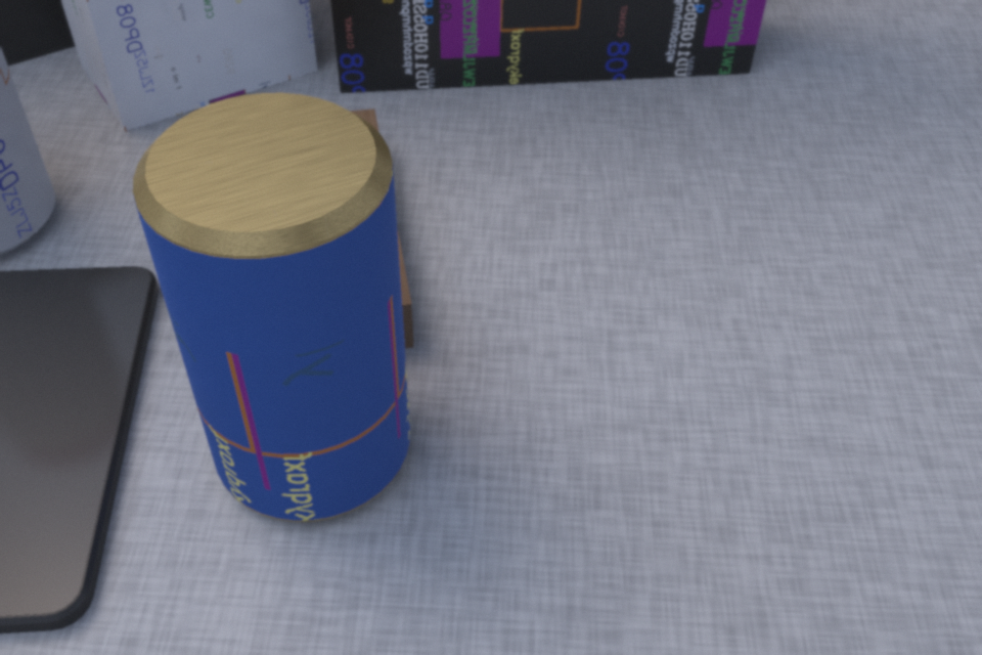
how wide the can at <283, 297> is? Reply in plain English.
Maybe 6.3 cm.
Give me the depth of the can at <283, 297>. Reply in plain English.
25 cm from the camera.
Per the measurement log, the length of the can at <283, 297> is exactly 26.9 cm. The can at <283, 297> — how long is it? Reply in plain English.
That's given as 26.9 cm.
